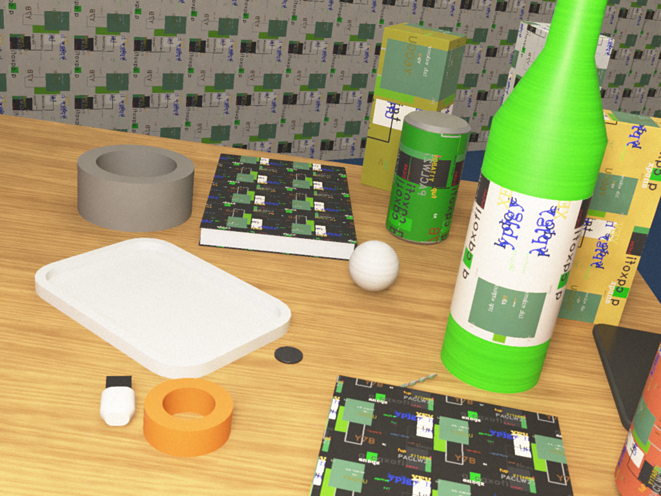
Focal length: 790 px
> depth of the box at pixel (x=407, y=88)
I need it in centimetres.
Approx. 86.4 centimeters.
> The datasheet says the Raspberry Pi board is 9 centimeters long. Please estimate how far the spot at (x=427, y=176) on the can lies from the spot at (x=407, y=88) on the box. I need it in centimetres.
Approx. 15.4 centimeters.
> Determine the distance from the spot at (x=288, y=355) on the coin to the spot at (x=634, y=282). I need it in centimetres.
Approx. 38.9 centimeters.
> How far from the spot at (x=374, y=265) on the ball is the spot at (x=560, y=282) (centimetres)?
Approx. 17 centimeters.
